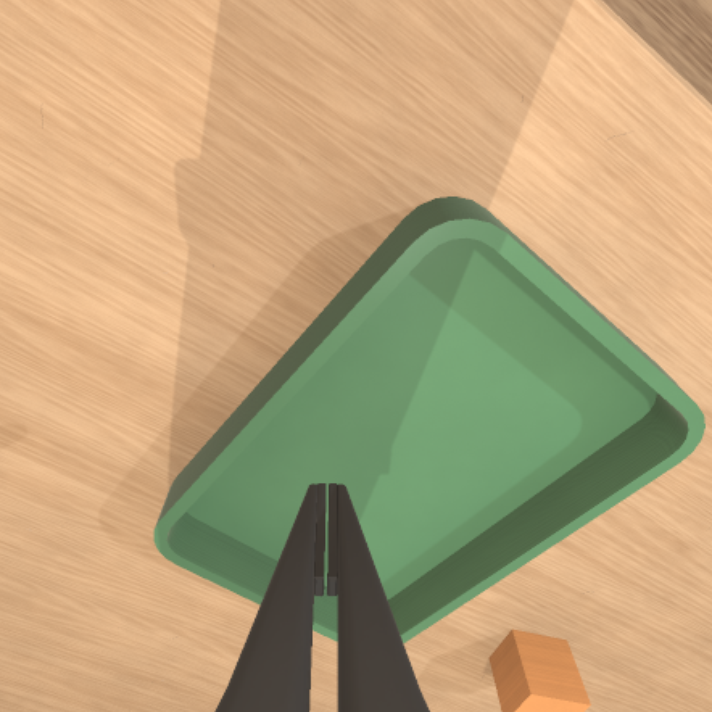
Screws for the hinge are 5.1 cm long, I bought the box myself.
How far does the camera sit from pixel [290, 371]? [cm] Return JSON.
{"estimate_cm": 21.3}
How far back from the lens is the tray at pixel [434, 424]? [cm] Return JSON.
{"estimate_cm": 25.5}
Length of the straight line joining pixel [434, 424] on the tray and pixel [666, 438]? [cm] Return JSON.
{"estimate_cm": 9.9}
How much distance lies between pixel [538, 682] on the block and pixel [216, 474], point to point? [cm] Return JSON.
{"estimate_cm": 23.6}
